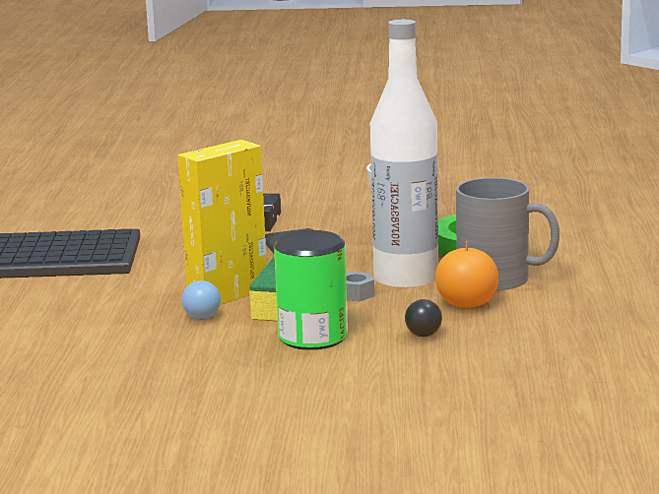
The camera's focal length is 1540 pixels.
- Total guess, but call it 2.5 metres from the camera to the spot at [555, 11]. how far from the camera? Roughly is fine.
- 3.3 metres.
